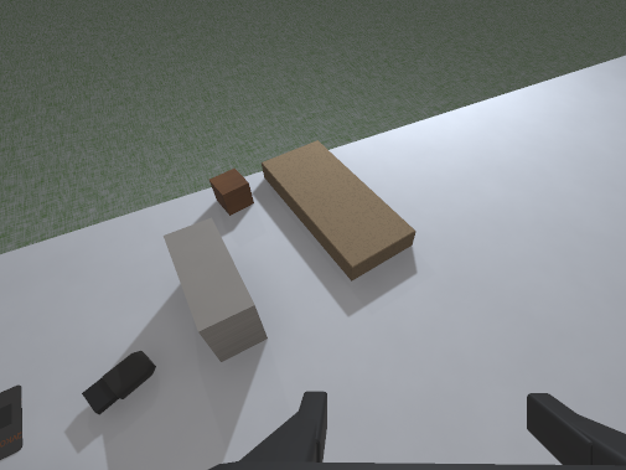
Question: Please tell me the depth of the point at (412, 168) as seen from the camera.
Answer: 17.8 inches

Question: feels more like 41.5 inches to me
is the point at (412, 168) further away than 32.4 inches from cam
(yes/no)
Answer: no

